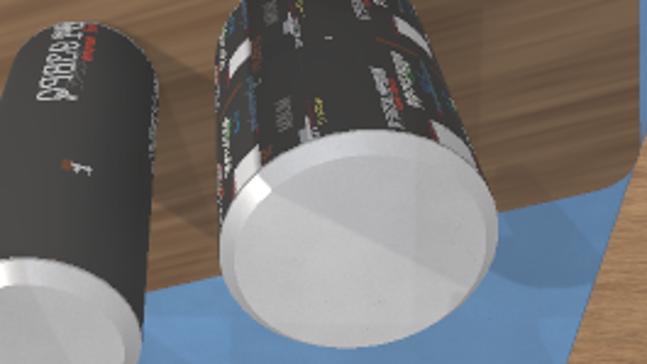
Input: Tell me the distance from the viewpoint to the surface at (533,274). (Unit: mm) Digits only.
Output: 414
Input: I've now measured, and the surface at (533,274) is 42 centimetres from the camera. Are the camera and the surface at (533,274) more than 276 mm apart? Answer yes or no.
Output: Yes
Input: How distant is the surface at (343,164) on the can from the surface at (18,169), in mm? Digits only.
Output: 88
